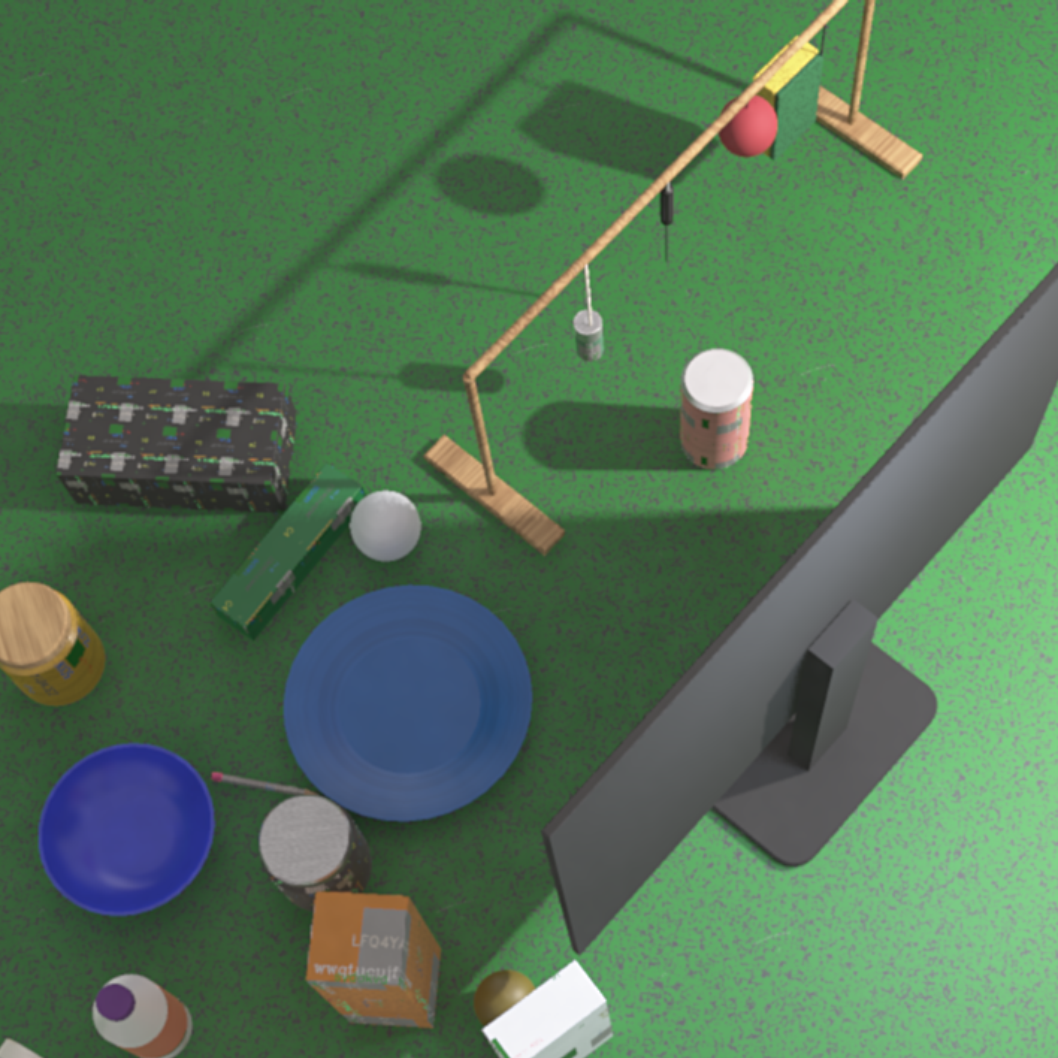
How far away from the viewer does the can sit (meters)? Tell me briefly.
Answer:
Around 1.64 metres.
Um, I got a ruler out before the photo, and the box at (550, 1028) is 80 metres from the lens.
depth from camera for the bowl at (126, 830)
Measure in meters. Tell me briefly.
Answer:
1.67 metres from the camera.
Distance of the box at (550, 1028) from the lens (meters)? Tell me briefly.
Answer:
About 1.41 metres, going by the photo. Is 80 metres a typo?
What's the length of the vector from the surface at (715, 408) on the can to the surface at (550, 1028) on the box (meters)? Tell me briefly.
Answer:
approx 0.6 metres
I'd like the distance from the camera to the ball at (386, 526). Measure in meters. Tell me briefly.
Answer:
About 1.68 metres from the camera.
